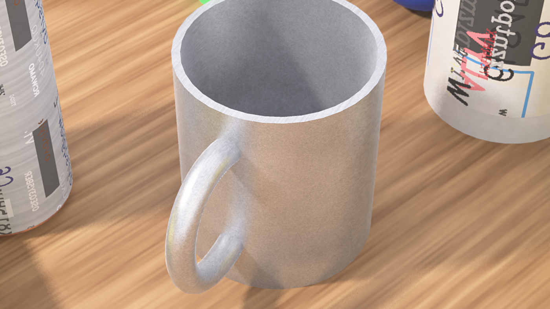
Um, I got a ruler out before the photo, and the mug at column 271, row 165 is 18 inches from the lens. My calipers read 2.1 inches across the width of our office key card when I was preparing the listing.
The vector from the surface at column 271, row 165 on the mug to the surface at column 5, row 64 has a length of 4.6 inches.
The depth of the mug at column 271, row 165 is 18 inches.
